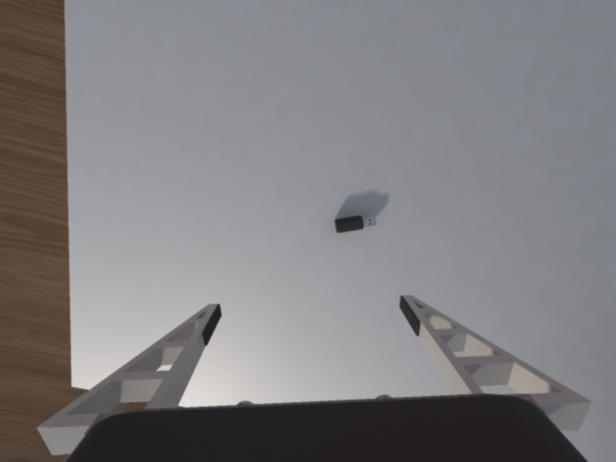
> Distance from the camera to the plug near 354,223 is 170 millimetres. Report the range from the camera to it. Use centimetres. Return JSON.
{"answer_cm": 17}
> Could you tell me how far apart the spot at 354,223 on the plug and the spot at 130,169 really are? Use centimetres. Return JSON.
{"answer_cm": 15.6}
